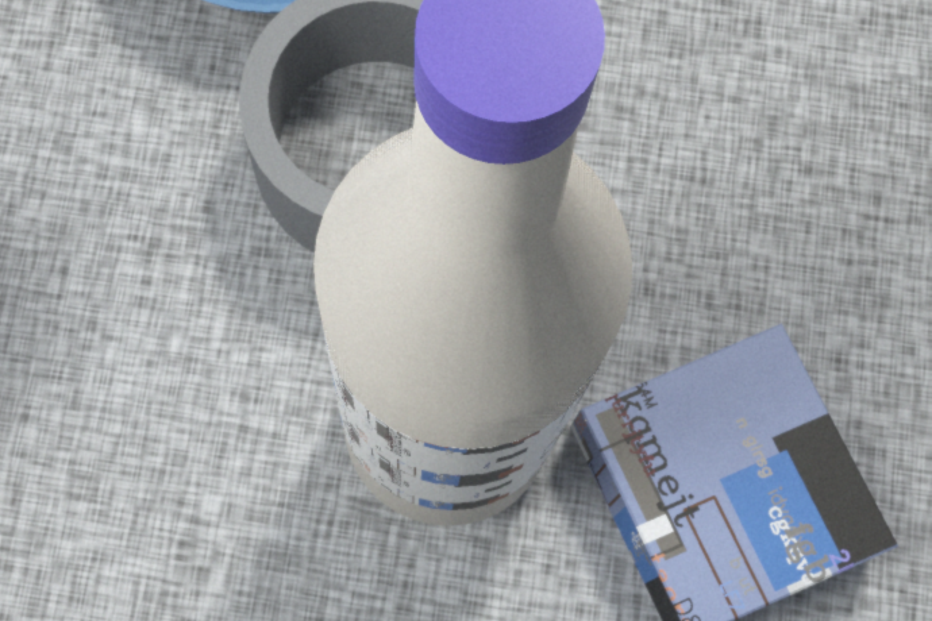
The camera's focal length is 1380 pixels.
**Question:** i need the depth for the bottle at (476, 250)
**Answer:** 27.2 centimeters

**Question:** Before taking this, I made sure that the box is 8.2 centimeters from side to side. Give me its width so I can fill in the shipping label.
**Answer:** 8.2 centimeters

